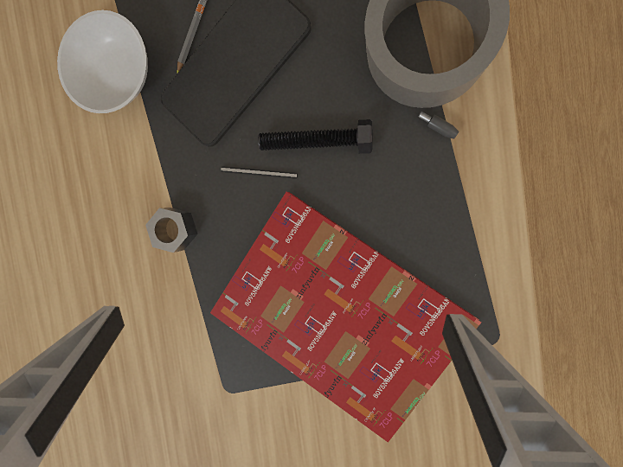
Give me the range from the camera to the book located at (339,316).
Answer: About 353 mm.
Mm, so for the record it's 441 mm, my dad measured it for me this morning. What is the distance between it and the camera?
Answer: 441 mm.
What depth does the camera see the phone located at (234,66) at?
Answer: About 441 mm.
